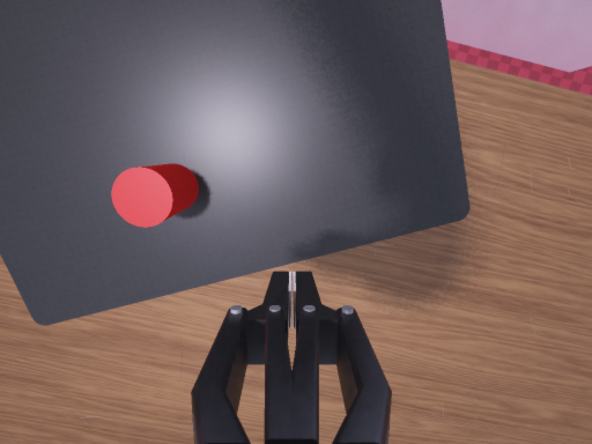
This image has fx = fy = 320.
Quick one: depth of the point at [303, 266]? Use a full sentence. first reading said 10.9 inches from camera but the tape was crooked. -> The camera sees the point at [303, 266] at a depth of 14 inches.
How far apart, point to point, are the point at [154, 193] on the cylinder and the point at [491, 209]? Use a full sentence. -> The point at [154, 193] on the cylinder and the point at [491, 209] are 13.4 inches apart.
